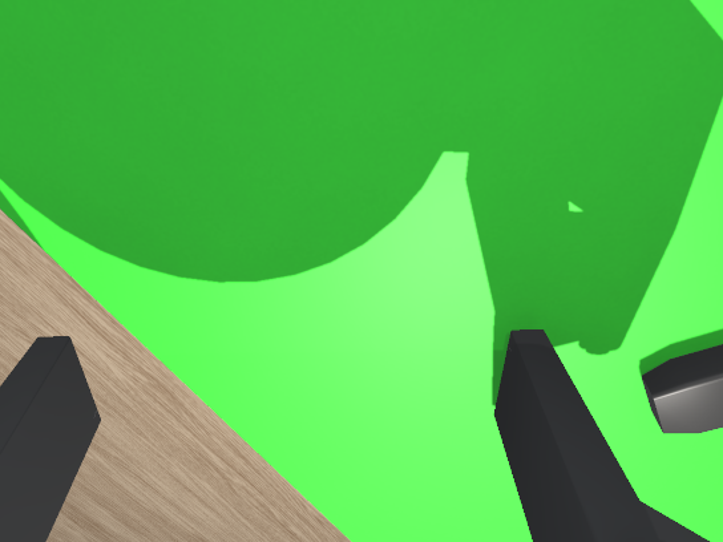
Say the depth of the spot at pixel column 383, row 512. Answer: 14.4 centimetres.
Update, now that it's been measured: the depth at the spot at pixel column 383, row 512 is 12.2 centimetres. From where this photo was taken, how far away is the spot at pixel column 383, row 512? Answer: 12.2 centimetres.
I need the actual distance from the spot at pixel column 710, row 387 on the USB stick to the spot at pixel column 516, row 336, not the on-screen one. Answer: 3.1 centimetres.
